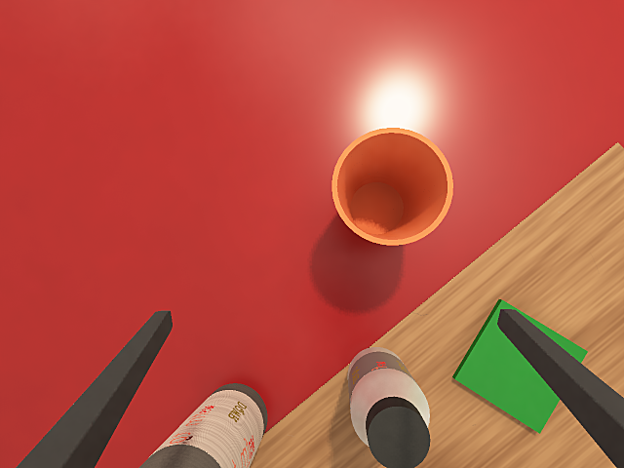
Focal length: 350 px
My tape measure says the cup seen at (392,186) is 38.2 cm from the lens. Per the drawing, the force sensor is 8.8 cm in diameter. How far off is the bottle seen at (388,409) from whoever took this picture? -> approximately 24.1 cm
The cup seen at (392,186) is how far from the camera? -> 38.2 cm
